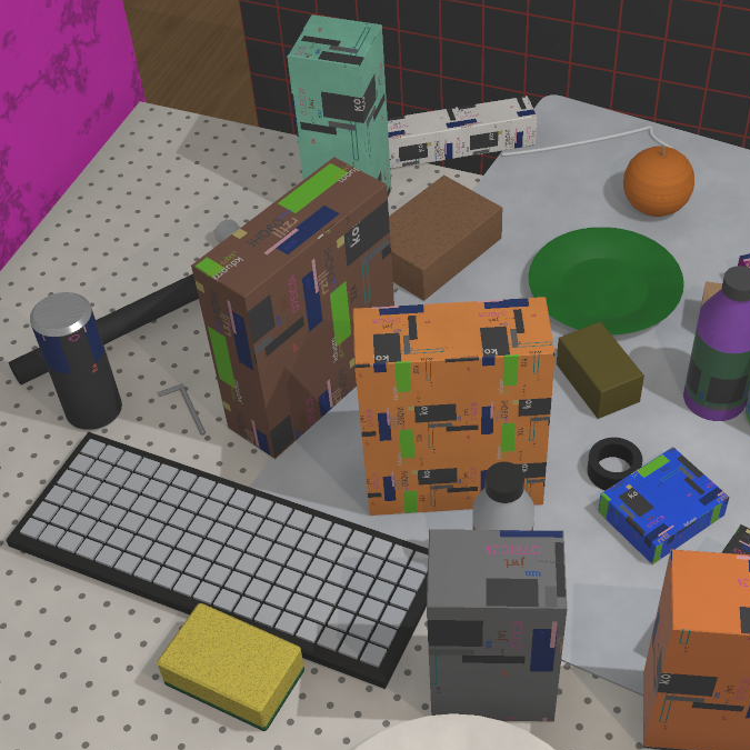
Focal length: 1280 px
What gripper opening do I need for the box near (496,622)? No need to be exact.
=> 0.09 m, roughly.
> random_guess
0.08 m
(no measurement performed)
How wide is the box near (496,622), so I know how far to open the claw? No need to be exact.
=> roughly 0.09 m
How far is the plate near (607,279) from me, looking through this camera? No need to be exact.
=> Approximately 1.29 m.
